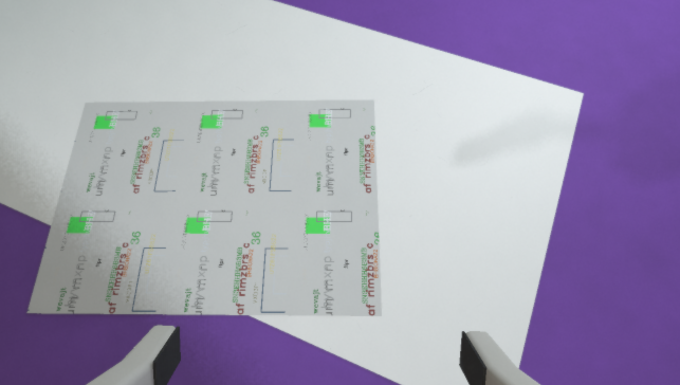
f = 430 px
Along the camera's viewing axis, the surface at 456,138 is 42 cm out.
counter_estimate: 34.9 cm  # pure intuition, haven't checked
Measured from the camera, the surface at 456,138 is 42 cm away.
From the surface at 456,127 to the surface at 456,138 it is 1.2 cm.
